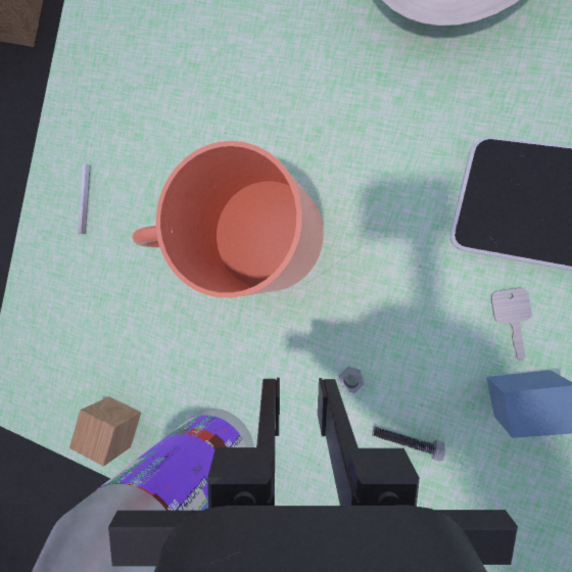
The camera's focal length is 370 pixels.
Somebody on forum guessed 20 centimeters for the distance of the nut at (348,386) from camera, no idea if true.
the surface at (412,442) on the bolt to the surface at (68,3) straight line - 46.5 centimeters
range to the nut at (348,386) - 27.5 centimeters
